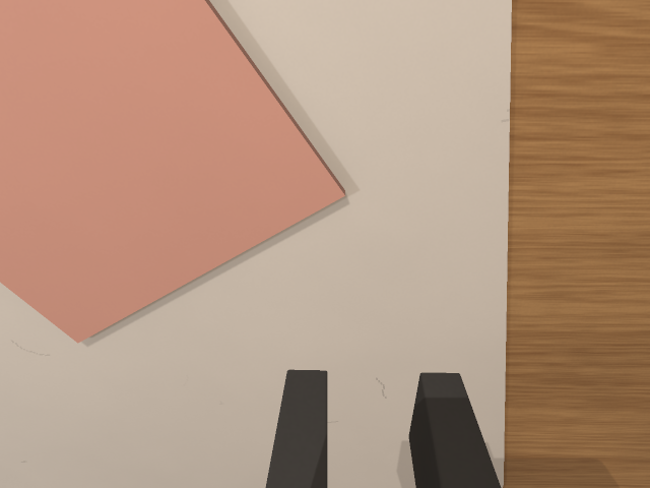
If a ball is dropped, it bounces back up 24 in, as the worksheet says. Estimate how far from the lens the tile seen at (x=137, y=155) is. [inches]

6 in.

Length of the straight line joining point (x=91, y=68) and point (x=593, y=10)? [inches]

5 in.

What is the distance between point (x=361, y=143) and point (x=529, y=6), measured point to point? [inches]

2 in.

